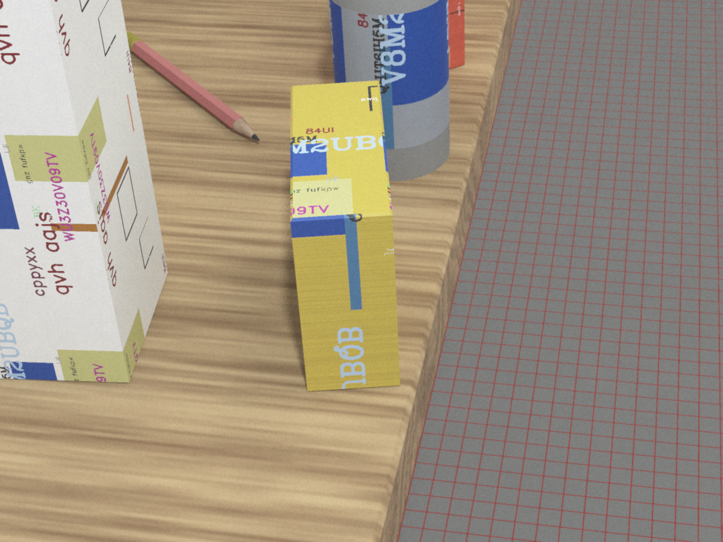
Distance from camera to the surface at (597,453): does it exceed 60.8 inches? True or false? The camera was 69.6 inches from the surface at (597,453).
True

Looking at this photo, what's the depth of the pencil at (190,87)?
The camera sees the pencil at (190,87) at a depth of 30.4 inches.

